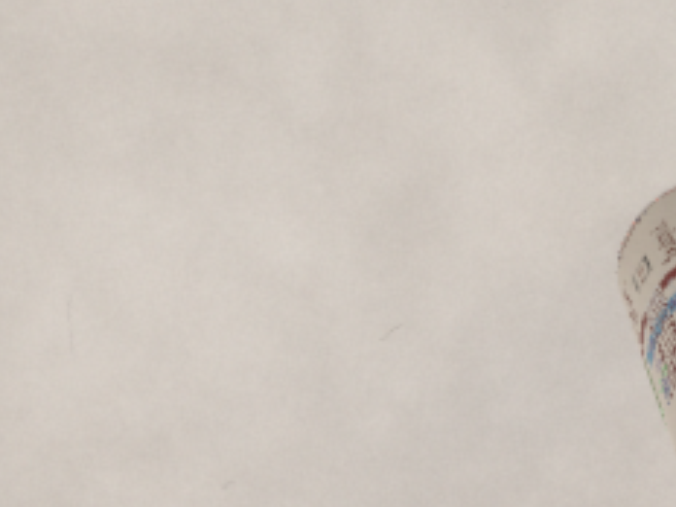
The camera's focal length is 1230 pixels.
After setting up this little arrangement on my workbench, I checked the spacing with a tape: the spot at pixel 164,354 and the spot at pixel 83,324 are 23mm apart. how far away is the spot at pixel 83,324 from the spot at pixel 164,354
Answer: 23mm
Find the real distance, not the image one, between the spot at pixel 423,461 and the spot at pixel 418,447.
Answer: approximately 5mm
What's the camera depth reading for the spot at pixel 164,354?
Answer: approximately 341mm
